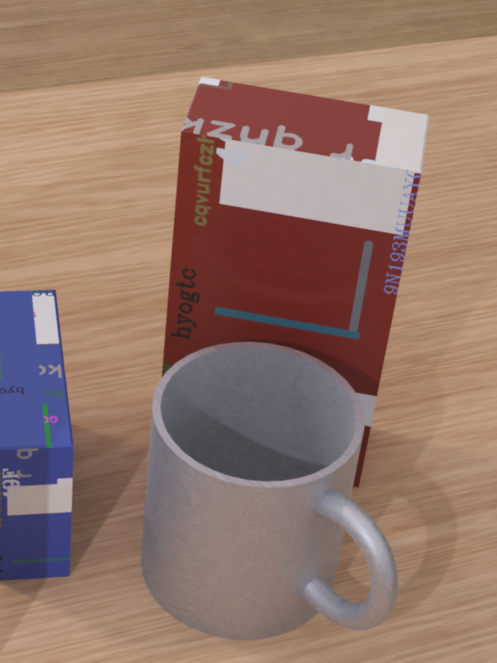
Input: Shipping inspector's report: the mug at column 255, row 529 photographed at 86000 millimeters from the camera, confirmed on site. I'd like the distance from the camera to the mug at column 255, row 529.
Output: Roughly 551 millimeters. The 86000 millimeters figure must have the wrong number or unit.
